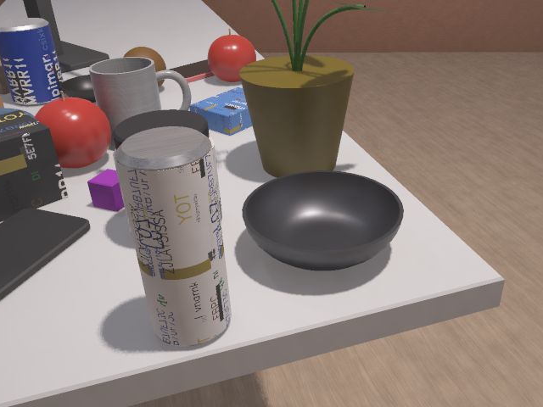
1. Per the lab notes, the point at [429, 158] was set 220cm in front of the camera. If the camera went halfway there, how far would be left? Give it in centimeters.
110cm
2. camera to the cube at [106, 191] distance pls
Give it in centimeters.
49.9cm
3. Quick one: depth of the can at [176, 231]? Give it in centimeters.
30cm
